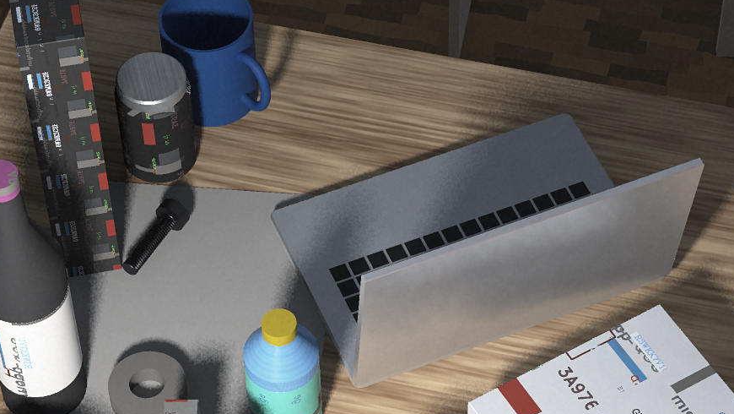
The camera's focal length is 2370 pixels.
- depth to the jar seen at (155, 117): 2.21 m
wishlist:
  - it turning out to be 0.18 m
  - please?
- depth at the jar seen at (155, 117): 2.21 m
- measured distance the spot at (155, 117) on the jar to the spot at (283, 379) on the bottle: 0.32 m
